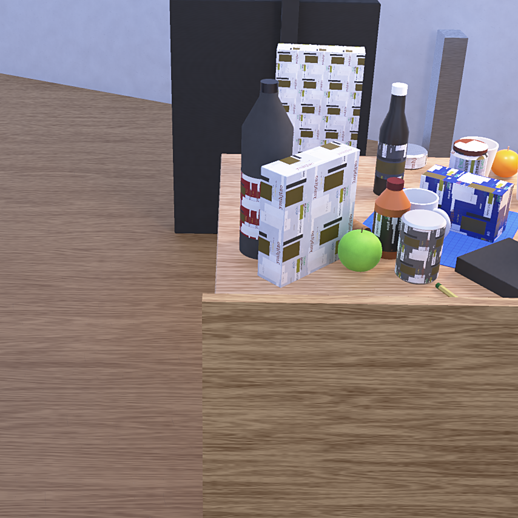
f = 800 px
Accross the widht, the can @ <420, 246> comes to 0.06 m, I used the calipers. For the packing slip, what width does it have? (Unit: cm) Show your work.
Physical size: about 6.0 cm, as given
No estimate is needed, so the answer is 6.0 cm.
